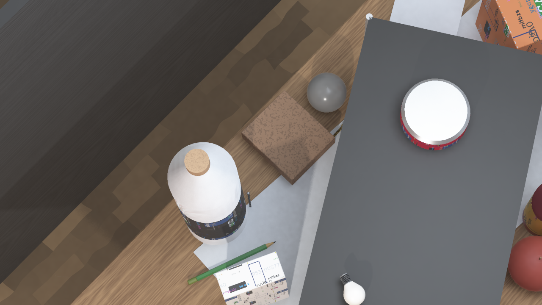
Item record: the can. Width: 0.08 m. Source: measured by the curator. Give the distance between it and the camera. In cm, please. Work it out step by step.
Real span = 8.0 cm (from the question)
Edge pixels: (402, 103), (467, 125)
Span in the image = sqrt((467 - 402)^2 + (125 - 103)^2) = 69 px
Focal length ≈ 1420 px
Depth = focal length * real span / span in the image = 1420 * 8.0 / 69 = 164.6 cm
